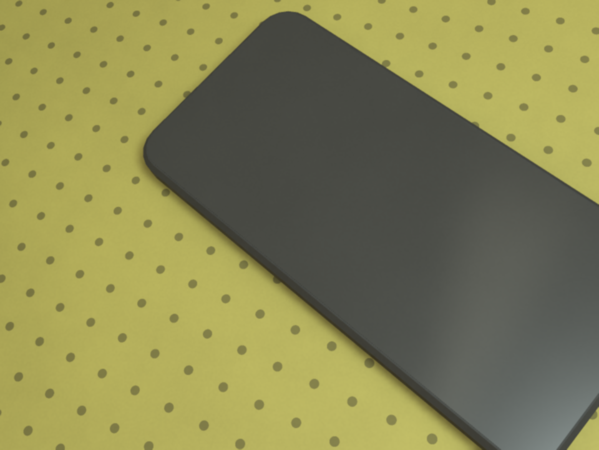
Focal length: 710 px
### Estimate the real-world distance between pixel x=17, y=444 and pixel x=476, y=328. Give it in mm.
127

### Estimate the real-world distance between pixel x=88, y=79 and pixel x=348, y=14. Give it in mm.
89

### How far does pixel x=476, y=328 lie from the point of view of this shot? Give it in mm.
181

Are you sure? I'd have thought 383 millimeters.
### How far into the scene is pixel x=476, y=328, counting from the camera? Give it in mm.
181

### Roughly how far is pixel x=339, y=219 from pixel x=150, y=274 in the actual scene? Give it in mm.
58

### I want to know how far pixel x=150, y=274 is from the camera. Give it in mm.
208

